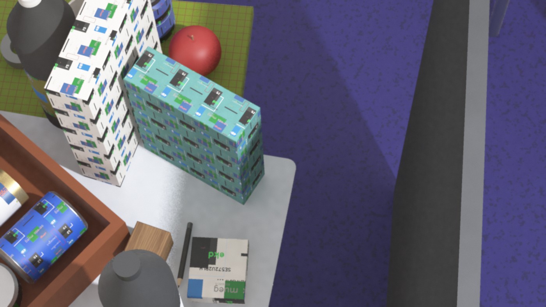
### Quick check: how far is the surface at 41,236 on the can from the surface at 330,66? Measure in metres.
roughly 1.1 m

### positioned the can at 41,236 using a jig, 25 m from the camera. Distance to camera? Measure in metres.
About 1.5 m, going by the photo. Is 25 m a typo?

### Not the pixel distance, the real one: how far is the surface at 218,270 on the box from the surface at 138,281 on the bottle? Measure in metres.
roughly 0.3 m

